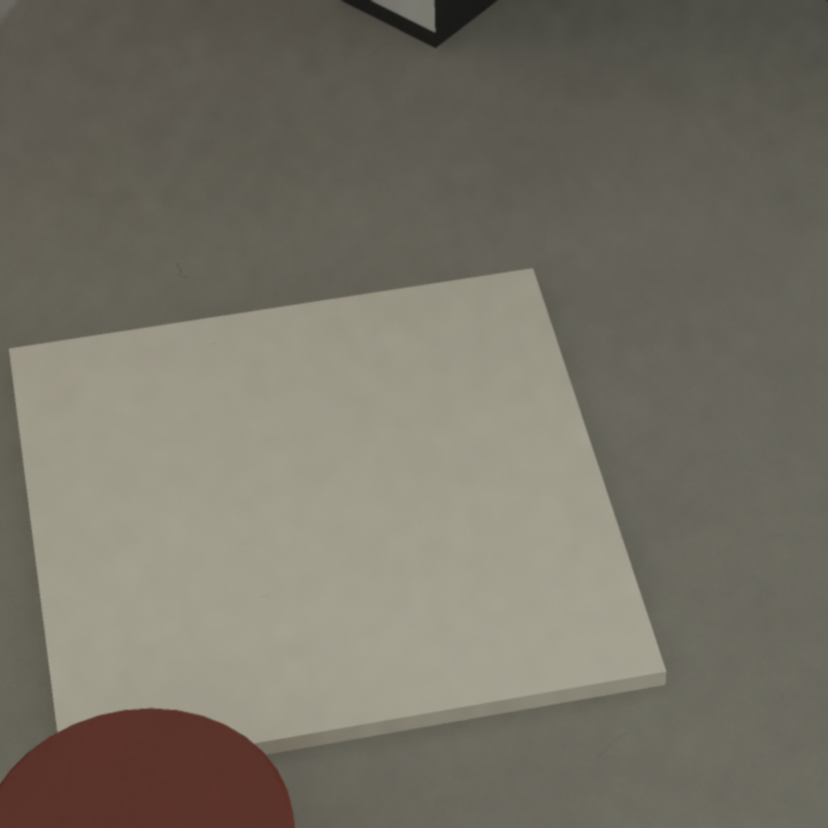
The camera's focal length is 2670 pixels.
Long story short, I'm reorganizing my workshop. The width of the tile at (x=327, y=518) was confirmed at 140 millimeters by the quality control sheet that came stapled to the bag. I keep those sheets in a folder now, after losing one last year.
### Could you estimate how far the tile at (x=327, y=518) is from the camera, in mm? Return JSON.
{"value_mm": 654}

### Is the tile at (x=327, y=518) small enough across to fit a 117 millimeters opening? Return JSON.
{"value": false}

